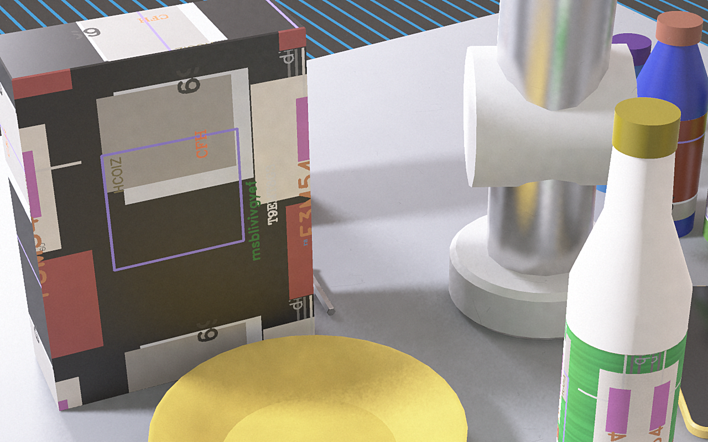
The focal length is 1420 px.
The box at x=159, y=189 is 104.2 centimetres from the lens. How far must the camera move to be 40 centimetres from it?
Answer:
64.2 centimetres
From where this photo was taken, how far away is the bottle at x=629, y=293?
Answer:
88 centimetres
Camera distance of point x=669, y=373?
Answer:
91.3 centimetres
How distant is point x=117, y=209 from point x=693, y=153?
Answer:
53.3 centimetres
